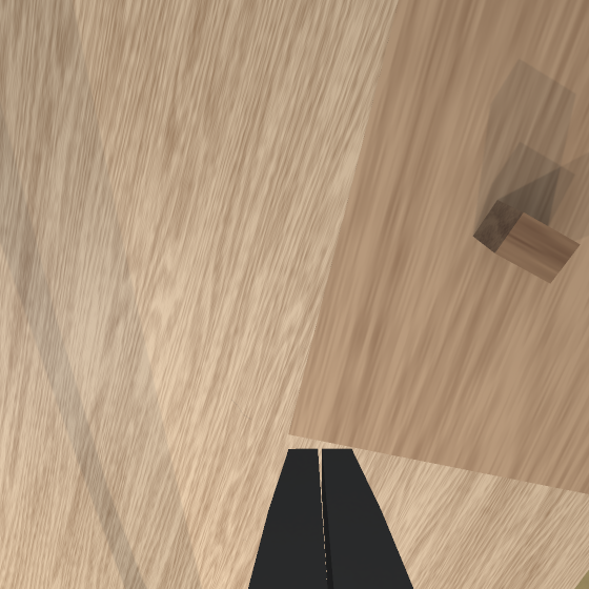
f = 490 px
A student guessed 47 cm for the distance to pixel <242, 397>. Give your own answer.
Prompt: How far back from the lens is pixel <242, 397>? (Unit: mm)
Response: Pixel <242, 397> sits 364 millimeters from the camera.

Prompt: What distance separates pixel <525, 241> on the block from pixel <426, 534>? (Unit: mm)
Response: Going straight from pixel <525, 241> on the block to pixel <426, 534> covers 266 millimeters.

